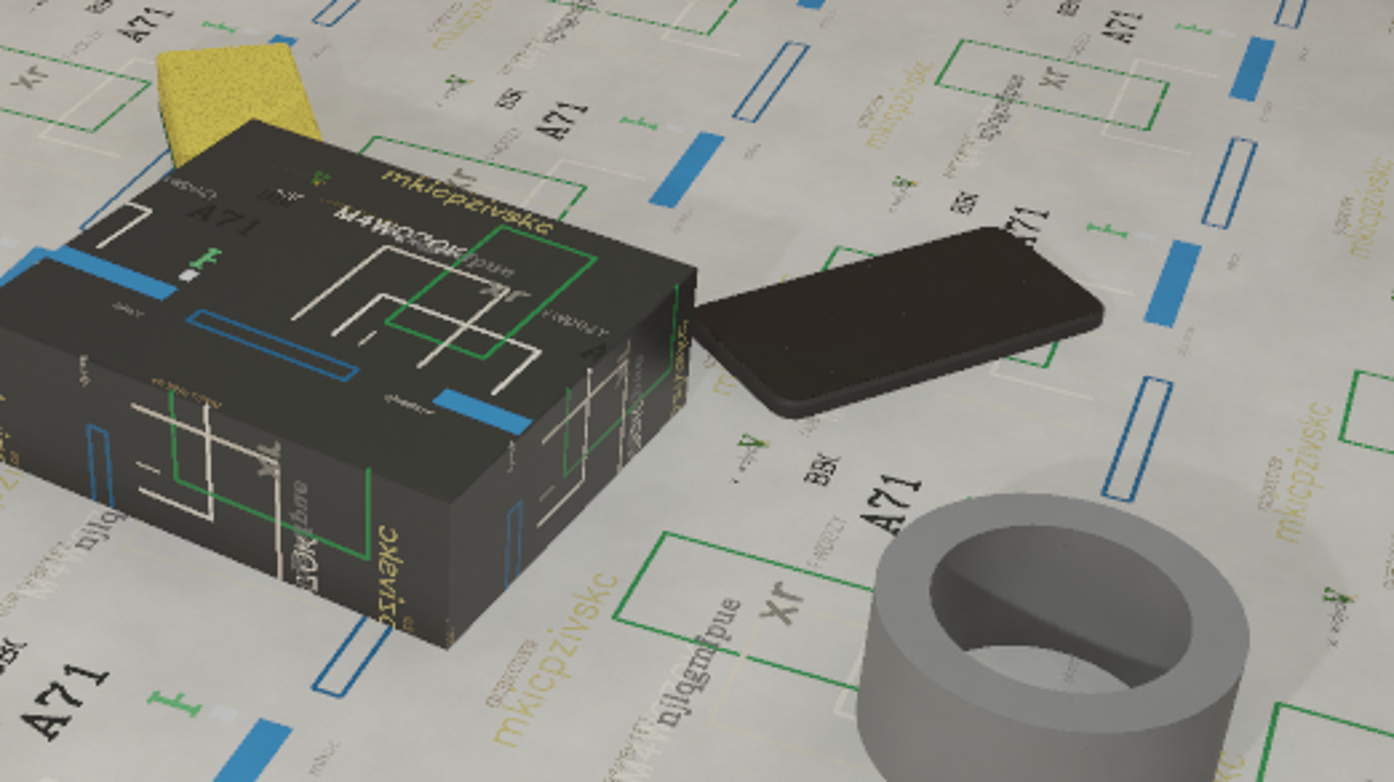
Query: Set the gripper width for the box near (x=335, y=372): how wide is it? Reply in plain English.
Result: My estimate is 7.9 in.
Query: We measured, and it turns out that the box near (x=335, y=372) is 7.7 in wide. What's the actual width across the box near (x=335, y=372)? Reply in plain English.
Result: According to the information above, 7.7 in.
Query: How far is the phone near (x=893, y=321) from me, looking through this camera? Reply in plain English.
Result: Depth: 34.8 in.
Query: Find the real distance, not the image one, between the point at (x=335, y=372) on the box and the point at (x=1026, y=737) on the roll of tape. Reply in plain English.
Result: I get 9.4 in.
